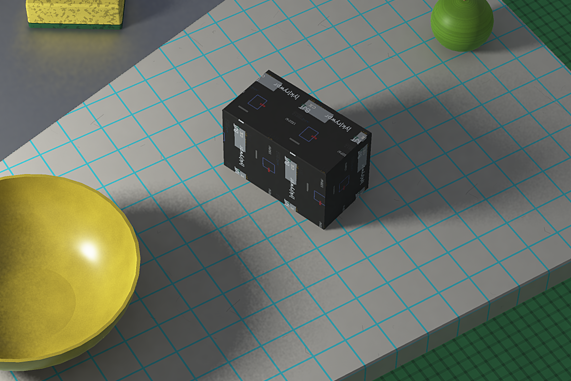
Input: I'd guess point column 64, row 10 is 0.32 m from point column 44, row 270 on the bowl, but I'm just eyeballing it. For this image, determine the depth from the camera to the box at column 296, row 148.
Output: Depth: 1.57 m.
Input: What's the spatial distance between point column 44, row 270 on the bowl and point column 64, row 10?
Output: Approximately 0.3 m.
